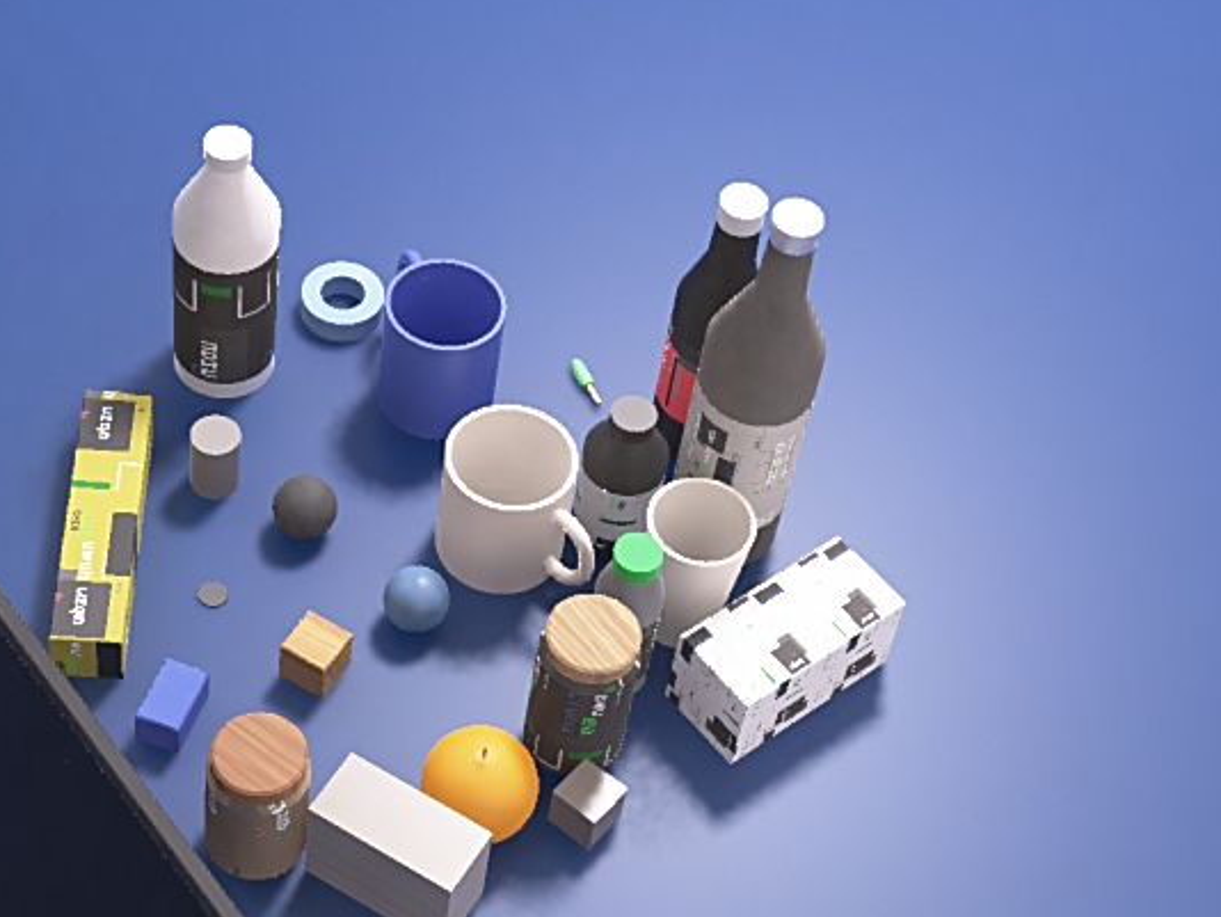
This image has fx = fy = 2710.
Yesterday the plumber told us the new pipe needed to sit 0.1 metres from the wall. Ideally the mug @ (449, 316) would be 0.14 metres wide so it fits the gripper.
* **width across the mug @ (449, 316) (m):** 0.08
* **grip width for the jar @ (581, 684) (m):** 0.06
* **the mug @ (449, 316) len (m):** 0.12
